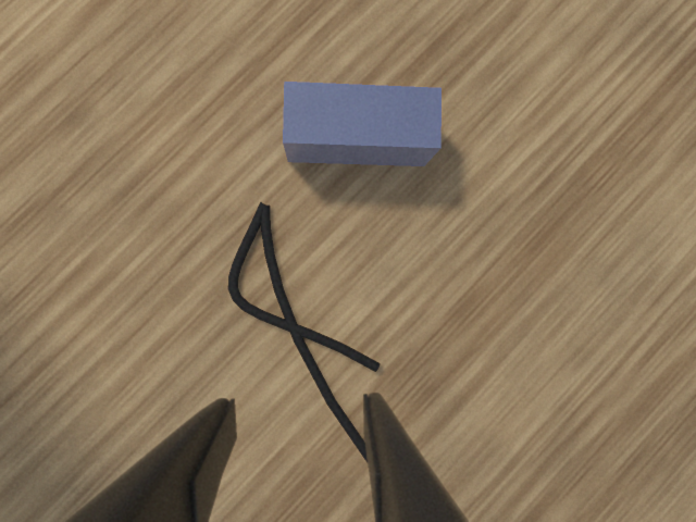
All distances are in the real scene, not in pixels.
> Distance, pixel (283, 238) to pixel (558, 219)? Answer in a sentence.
A straight line from pixel (283, 238) to pixel (558, 219) would be 16 cm long.
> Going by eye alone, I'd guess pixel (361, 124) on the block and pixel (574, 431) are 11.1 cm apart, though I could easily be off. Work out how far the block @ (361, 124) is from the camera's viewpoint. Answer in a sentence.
The block @ (361, 124) is at a depth of 23.7 cm.
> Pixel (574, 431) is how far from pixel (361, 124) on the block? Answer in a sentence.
The direct distance between pixel (361, 124) on the block and pixel (574, 431) works out to 21 cm.
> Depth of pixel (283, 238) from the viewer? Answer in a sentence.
Measured from the camera, pixel (283, 238) is 27.1 cm away.
